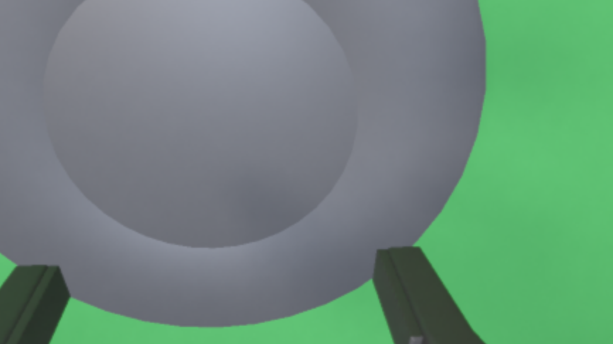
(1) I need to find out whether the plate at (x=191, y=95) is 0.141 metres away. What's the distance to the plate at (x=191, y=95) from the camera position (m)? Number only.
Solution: 0.192
